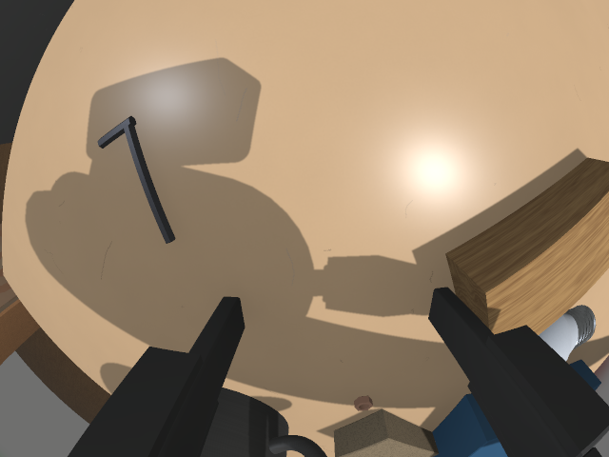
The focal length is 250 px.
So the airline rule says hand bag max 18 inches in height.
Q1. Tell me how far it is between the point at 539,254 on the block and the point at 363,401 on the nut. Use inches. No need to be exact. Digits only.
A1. 5

